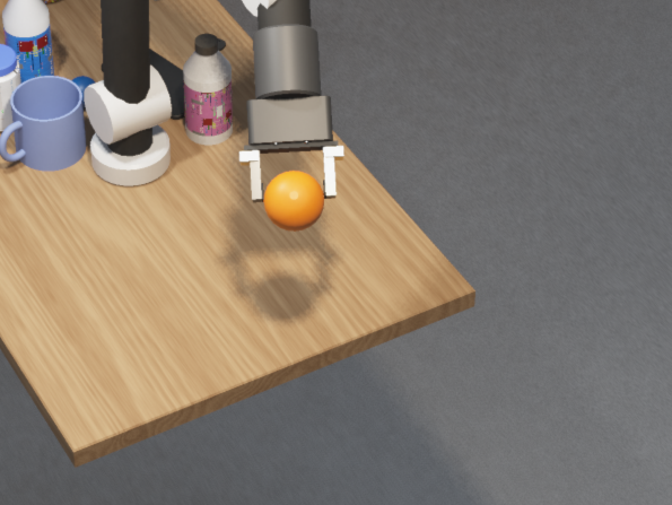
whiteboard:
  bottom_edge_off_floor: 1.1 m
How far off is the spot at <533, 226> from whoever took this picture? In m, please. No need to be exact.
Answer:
3.9
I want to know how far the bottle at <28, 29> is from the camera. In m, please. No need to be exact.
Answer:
2.8
